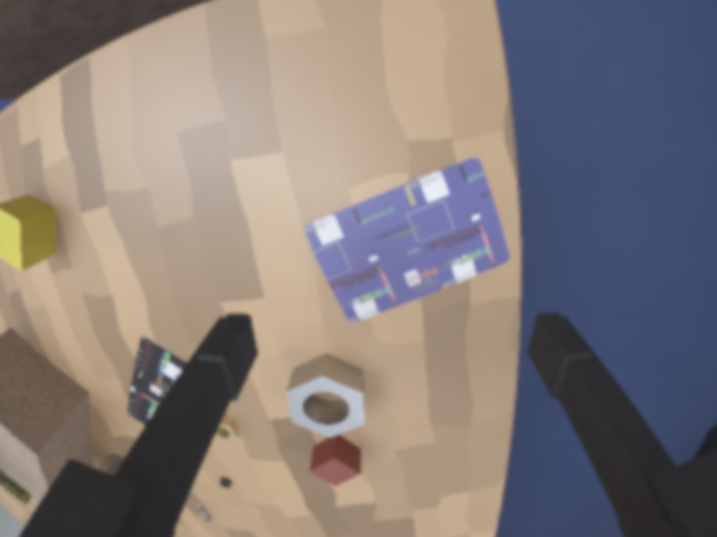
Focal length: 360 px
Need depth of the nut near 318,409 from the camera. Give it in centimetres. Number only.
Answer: 18.9
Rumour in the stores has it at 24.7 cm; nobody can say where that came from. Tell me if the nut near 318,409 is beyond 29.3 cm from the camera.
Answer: No
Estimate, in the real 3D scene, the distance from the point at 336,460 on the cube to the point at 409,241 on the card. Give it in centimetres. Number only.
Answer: 13.3
